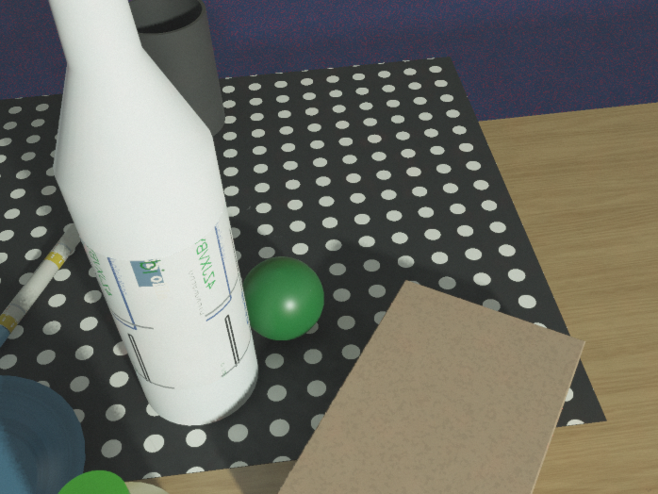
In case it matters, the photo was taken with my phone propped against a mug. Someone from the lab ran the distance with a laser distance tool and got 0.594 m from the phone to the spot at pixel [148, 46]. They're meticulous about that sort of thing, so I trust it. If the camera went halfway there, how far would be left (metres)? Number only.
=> 0.297
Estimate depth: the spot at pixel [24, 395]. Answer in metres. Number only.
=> 0.458
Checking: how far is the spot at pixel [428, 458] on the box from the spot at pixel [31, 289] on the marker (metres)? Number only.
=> 0.319
